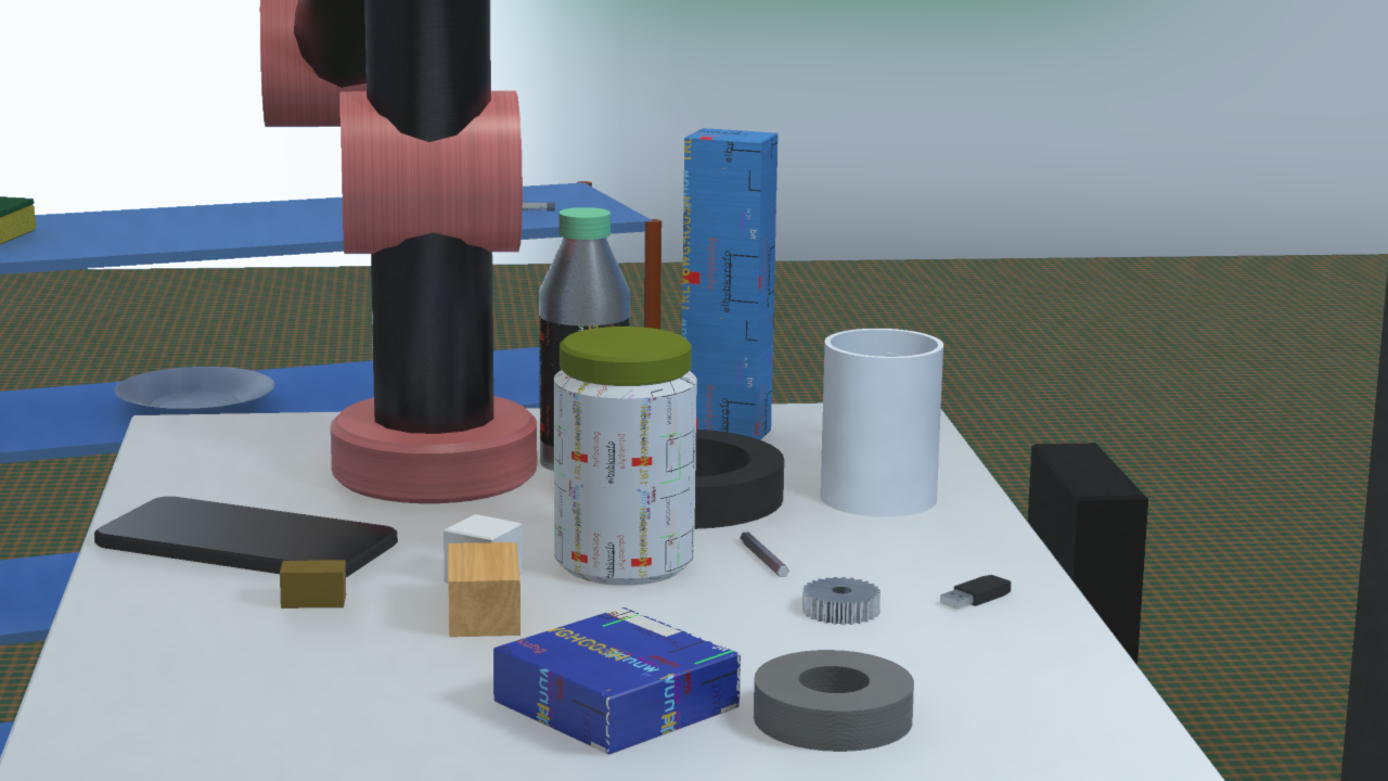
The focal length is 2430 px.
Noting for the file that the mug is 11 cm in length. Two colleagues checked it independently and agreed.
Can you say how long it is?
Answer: 11 cm.
